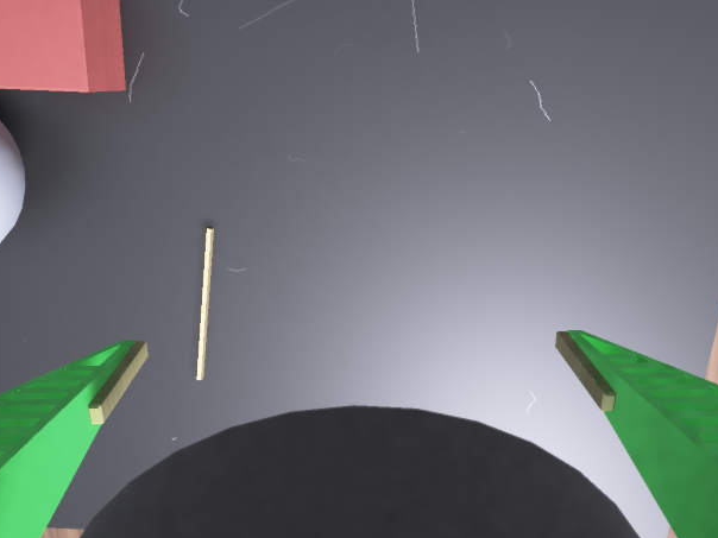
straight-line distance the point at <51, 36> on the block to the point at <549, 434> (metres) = 0.24
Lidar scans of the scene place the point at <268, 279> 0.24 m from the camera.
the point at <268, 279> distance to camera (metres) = 0.24
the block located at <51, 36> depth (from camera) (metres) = 0.18
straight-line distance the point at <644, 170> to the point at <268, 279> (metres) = 0.15
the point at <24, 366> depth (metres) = 0.25
